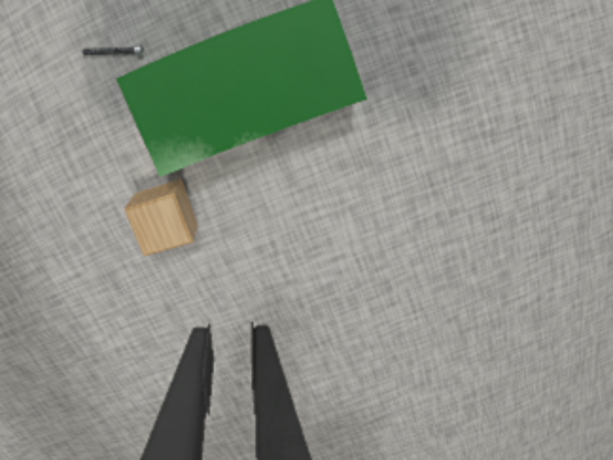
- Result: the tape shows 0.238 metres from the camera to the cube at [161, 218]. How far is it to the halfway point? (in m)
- 0.119 metres
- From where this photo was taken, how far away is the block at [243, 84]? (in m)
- 0.206 metres
